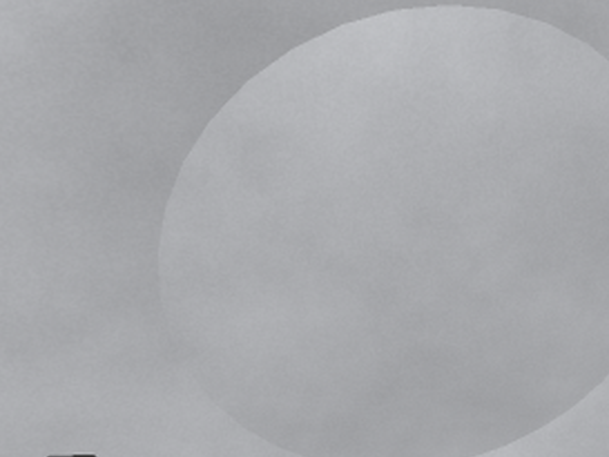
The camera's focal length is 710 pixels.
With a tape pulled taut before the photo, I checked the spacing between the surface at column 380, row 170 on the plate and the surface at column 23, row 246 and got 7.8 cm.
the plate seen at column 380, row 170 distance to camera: 17 cm
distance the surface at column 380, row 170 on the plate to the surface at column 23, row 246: 7.8 cm
